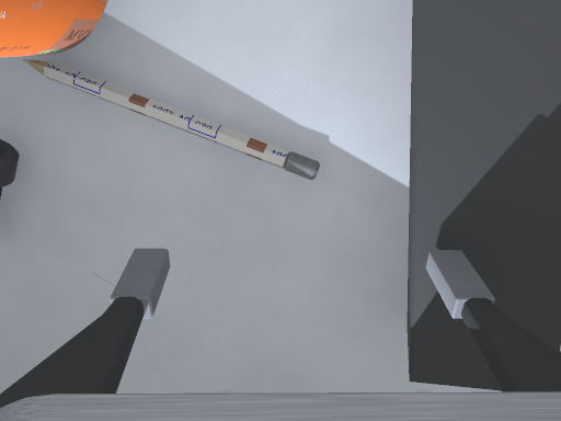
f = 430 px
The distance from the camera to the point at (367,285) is 0.191 metres.
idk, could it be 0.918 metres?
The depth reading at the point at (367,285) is 0.191 metres.
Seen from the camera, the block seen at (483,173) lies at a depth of 0.127 metres.
